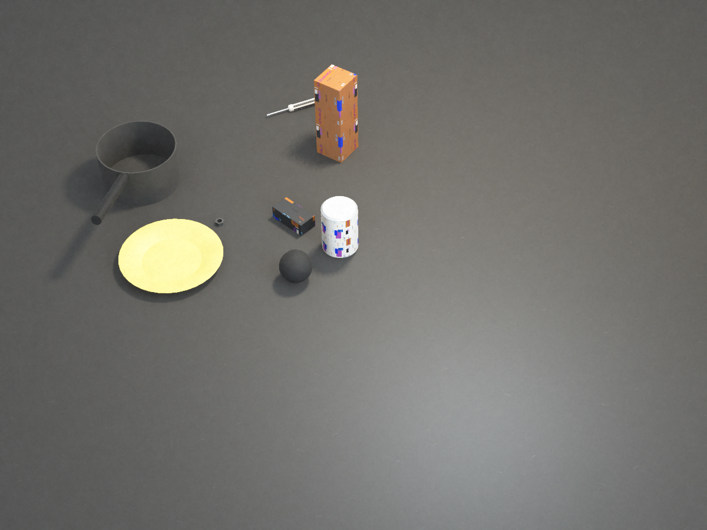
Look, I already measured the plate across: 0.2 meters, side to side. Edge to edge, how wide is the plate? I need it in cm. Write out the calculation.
Physical size ≈ 20.0 cm (from the question)
Answer: 20.0 cm
